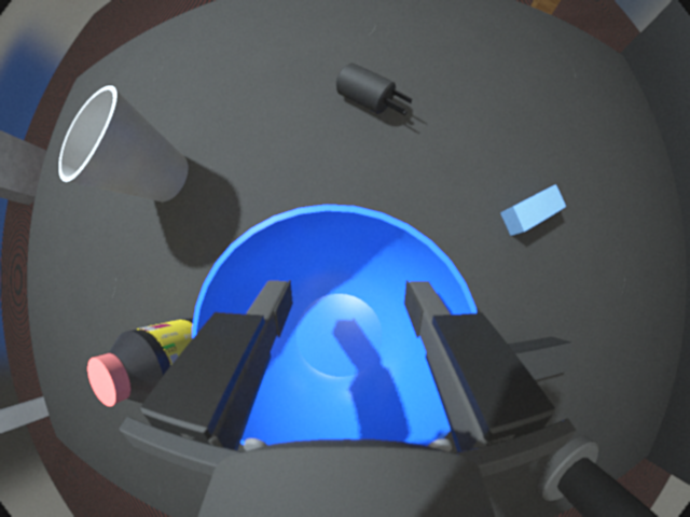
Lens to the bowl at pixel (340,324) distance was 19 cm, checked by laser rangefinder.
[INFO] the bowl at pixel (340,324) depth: 19 cm
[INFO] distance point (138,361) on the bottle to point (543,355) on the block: 28.1 cm
